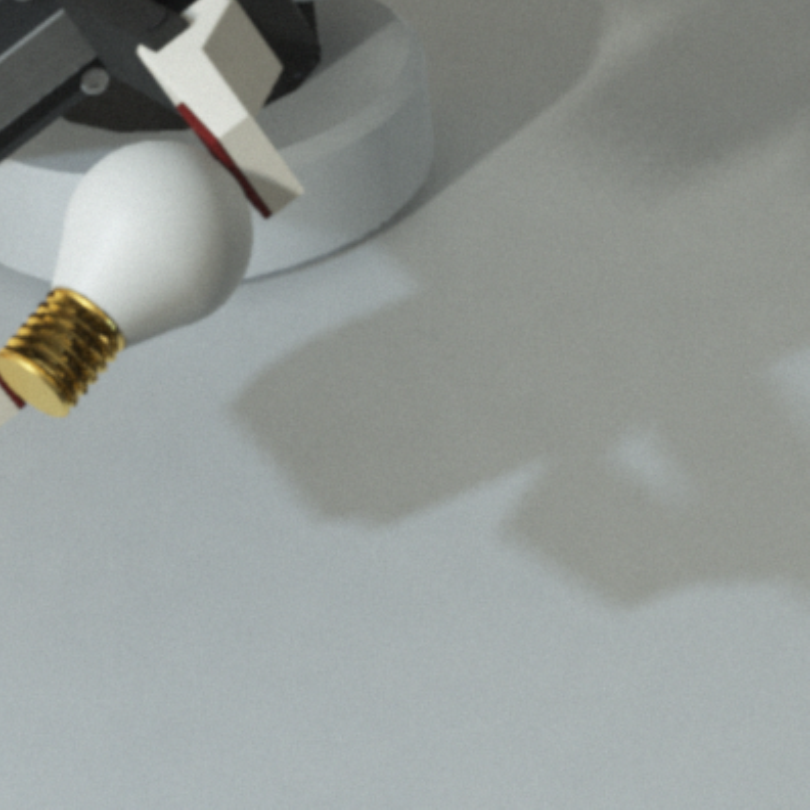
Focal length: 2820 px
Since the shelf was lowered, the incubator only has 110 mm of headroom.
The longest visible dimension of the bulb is 42 mm.
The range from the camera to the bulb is 404 mm.
